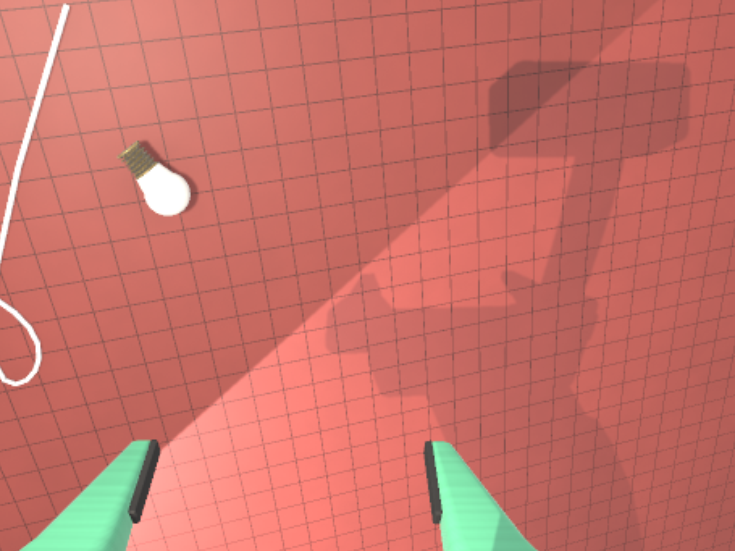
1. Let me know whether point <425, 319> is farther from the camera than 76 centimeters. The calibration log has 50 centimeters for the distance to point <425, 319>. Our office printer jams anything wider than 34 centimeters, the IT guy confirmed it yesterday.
Nope.
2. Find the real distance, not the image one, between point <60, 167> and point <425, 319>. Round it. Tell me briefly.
I get 31 centimeters.
